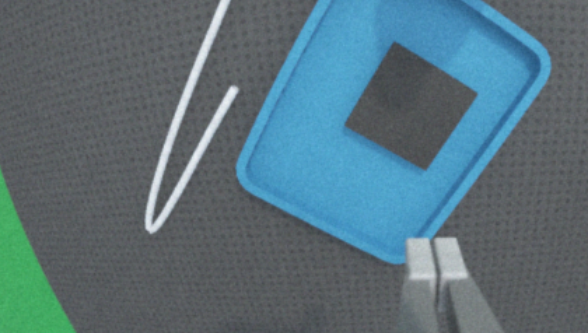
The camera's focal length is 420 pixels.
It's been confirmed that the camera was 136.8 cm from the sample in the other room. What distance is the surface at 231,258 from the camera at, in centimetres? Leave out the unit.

37.3

